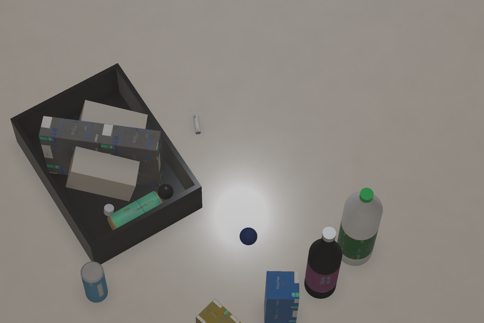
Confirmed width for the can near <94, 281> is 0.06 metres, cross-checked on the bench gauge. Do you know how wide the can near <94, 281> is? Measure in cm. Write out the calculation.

True size = 6.0 cm (from the question)
So the width is 6.0 cm.
